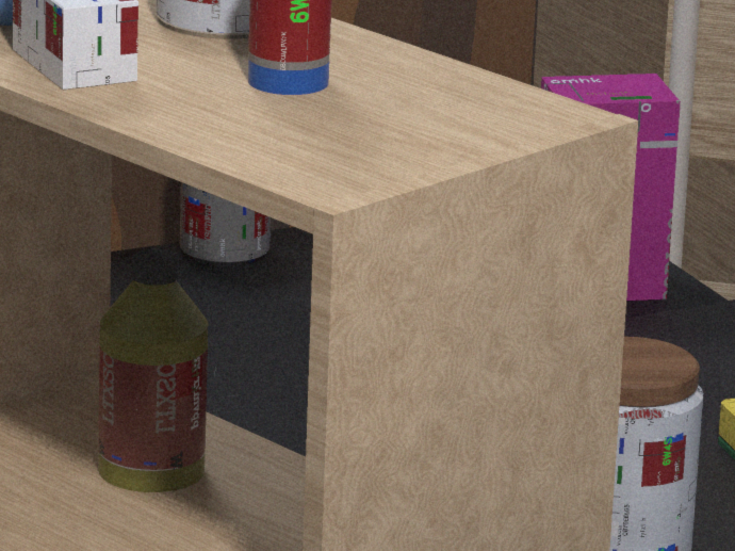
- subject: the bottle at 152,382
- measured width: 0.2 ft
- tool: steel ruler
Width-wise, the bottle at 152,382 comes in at 0.2 ft.
